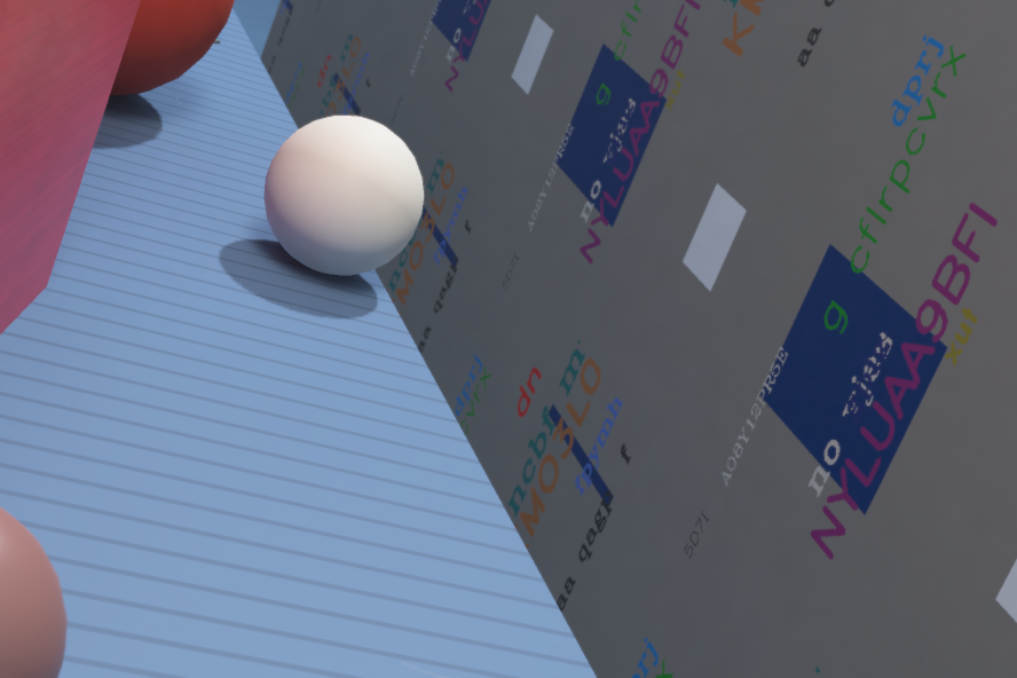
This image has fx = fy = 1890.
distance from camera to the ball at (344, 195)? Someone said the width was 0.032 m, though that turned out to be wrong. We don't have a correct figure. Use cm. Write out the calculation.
Real size ≈ 3.9 cm
Endpoints: (287, 251), (400, 138)
Apparent size = √((400 − 287)² + (251 − 138)²) = 160 px
Depth = focal length × real size / apparent size = 1890 × 3.9 / 160 = 46.1 cm
